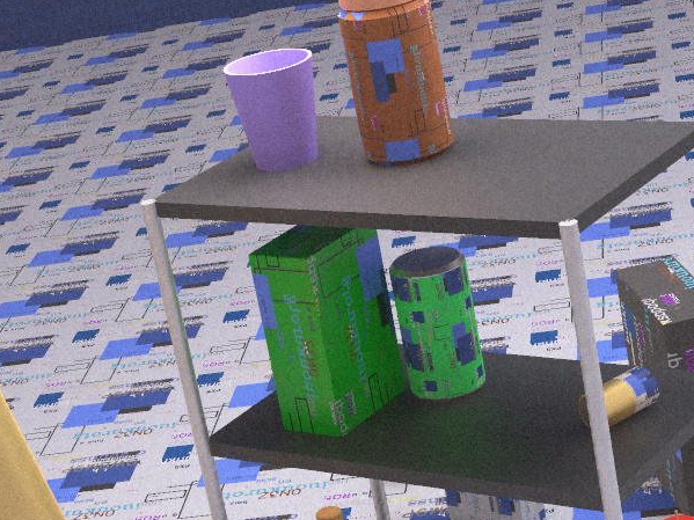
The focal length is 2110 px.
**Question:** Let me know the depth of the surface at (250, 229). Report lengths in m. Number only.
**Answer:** 3.14

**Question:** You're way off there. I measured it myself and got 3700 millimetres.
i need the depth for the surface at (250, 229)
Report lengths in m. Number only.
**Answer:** 3.7

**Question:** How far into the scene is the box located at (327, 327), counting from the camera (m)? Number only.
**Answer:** 2.08

